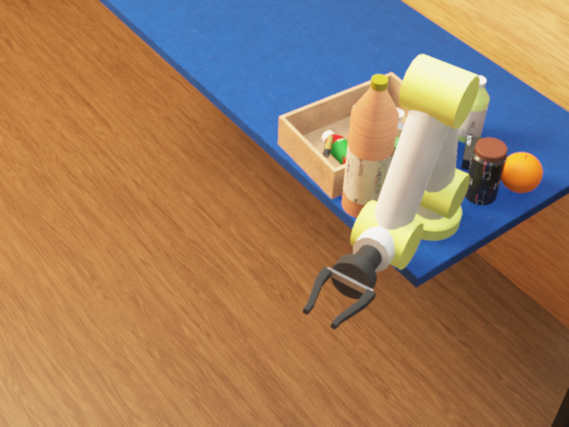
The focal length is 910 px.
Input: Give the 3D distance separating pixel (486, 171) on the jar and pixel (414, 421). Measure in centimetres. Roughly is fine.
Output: 76
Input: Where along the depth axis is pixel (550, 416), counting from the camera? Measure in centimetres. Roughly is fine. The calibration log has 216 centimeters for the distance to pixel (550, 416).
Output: 216
